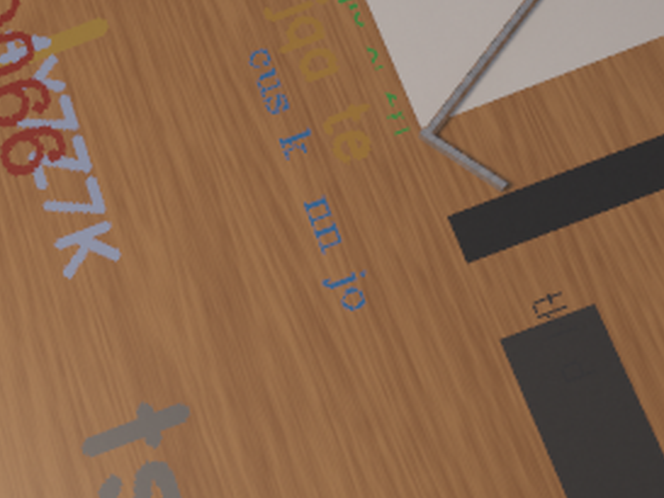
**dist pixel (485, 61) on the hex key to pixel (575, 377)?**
Estimated: 82mm.

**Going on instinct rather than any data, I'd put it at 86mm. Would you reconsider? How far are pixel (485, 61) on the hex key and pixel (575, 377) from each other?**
Just about 82mm.

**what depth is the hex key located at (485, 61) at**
Around 278mm.

